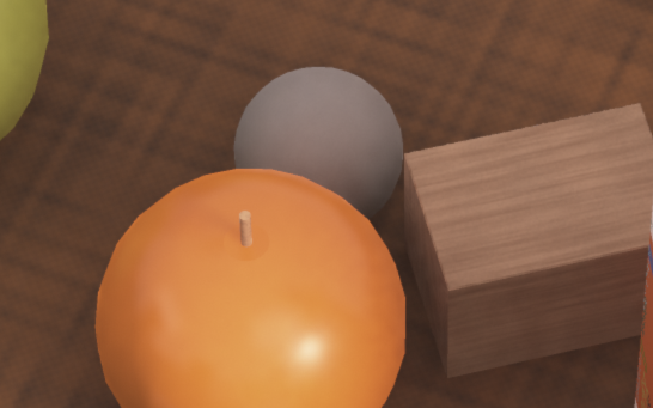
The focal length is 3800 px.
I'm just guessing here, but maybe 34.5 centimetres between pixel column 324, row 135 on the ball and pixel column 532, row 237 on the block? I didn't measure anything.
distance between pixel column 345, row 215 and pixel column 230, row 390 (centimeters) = 4.9
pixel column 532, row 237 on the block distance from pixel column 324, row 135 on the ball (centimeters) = 5.5
